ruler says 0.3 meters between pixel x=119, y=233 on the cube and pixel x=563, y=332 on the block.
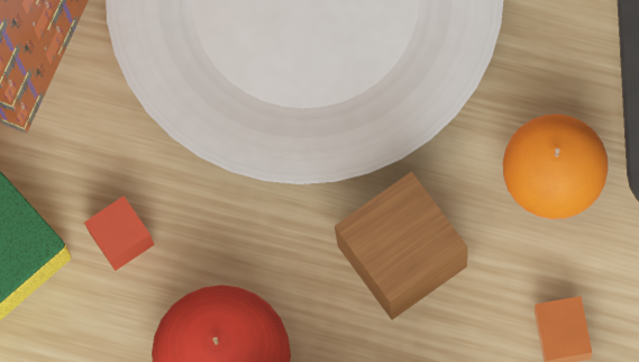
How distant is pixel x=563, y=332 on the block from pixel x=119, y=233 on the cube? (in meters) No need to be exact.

Straight line: 0.3 meters.

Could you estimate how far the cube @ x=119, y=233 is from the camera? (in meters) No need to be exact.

The camera is 2 meters from the cube @ x=119, y=233.

